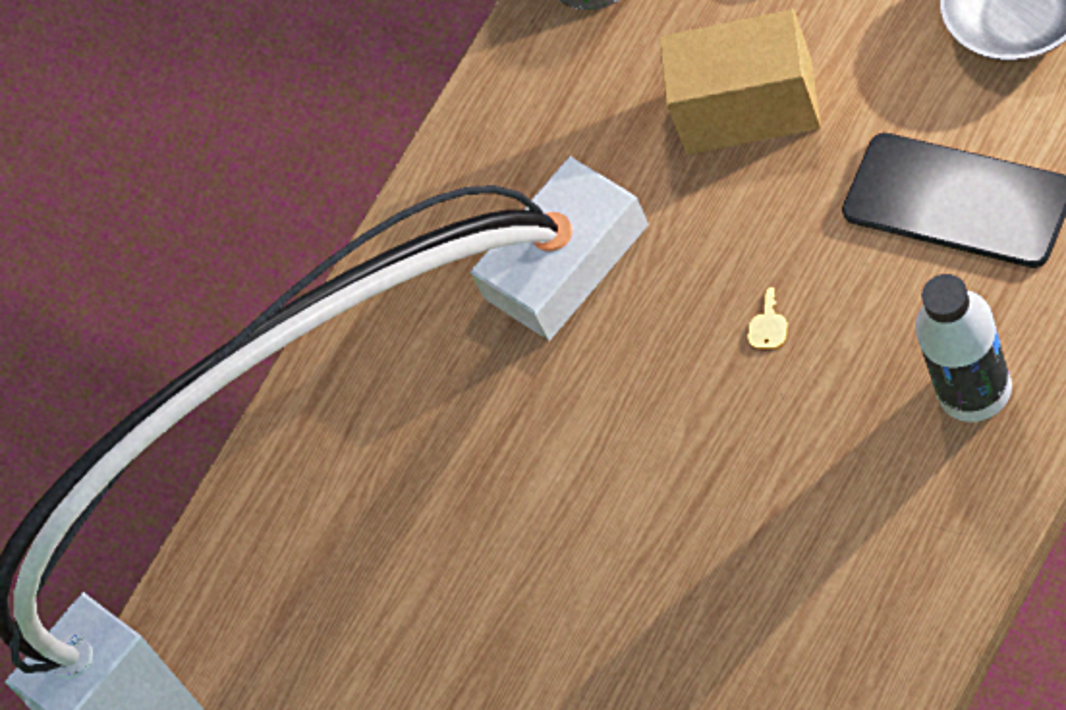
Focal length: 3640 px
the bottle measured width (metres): 0.05
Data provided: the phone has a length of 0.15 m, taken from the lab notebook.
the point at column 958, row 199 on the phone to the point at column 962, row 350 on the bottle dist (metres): 0.19
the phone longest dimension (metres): 0.15
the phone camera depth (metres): 2.51
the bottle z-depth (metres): 2.35
